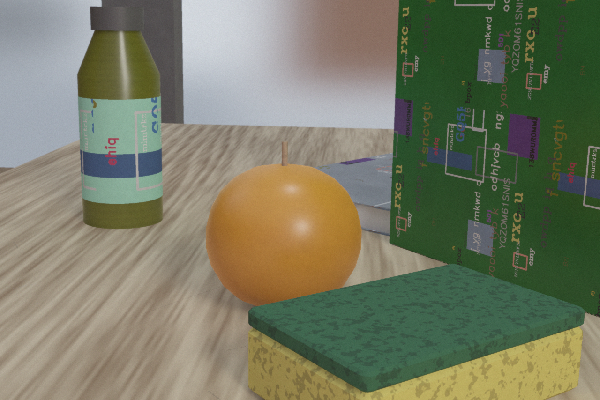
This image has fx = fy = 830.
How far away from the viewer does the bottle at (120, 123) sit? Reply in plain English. The distance from the camera to the bottle at (120, 123) is 46.6 cm.
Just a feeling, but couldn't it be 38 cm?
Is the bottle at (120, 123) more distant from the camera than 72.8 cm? no
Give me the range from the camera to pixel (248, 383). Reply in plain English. The z-distance from the camera to pixel (248, 383) is 28.1 cm.
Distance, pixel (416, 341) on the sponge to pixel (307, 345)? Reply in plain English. The distance from pixel (416, 341) on the sponge to pixel (307, 345) is 3.2 cm.
